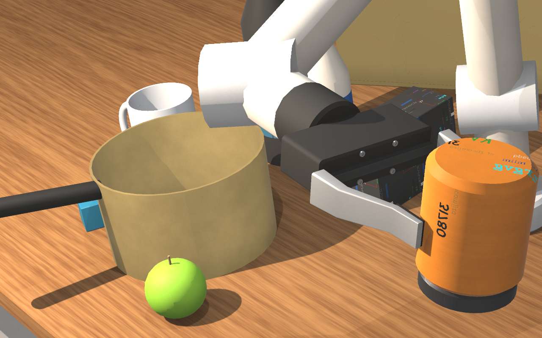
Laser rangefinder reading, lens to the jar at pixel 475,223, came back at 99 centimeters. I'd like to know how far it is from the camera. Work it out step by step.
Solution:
Depth ≈ 99.0 cm (as stated)
So the depth is 99.0 cm.
